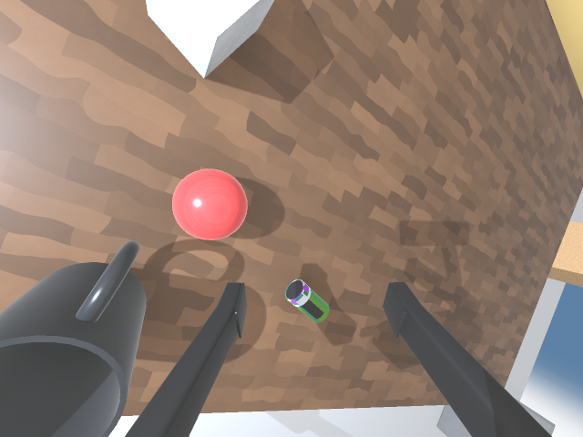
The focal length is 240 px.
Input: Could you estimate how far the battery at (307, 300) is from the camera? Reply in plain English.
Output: The scene depth at the battery at (307, 300) is 250 mm.
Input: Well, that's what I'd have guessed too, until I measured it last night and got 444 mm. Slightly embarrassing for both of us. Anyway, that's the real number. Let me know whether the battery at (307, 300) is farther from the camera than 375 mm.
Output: Yes.
